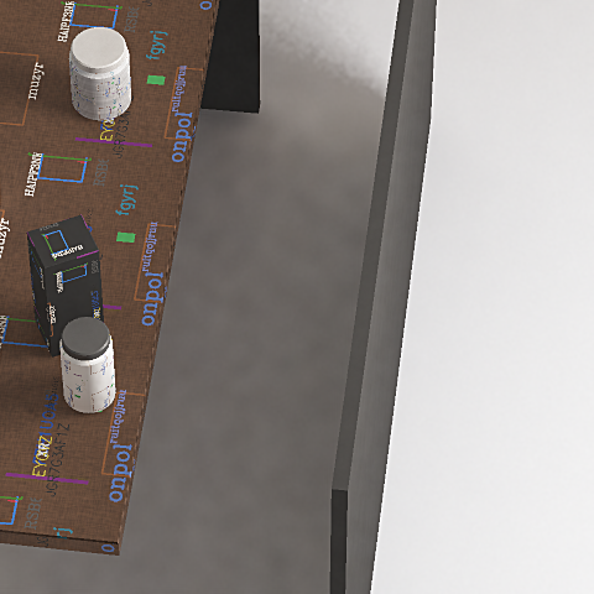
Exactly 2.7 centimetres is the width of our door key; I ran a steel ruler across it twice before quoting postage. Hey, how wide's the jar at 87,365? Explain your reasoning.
Distance from the camera ≈ 452.2 cm
Edges: (62, 367), (113, 362)
Size in the image = √((113 - 62)² + (367 - 362)²) = 51 px
Focal length ≈ 3520 px
Physical size = distance from the camera × size in the image / focal length = 452.2 × 51 / 3520 = 6.6 cm
